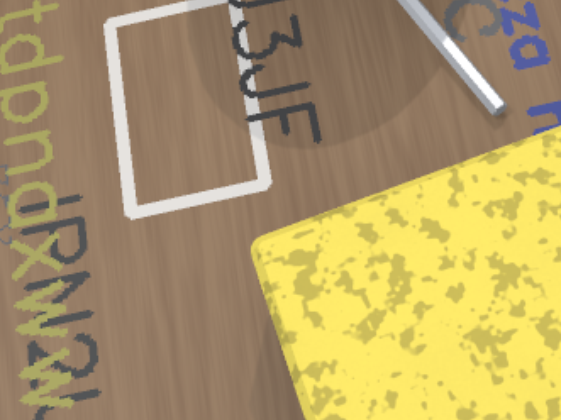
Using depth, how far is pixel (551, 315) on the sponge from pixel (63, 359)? ~10.6 centimeters.
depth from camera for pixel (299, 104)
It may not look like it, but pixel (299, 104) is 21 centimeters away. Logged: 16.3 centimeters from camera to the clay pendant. 21 centimeters.
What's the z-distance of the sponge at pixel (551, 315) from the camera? ~15.6 centimeters.
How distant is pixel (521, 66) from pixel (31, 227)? ~11.7 centimeters.
